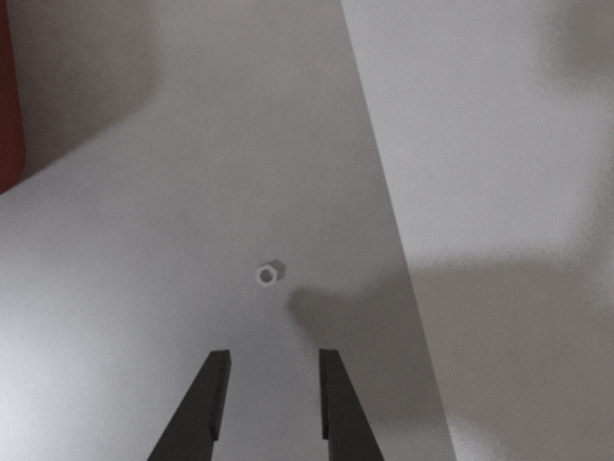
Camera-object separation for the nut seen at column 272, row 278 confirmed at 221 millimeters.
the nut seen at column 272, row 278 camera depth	221 millimeters.
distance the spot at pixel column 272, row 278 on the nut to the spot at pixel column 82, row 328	104 millimeters.
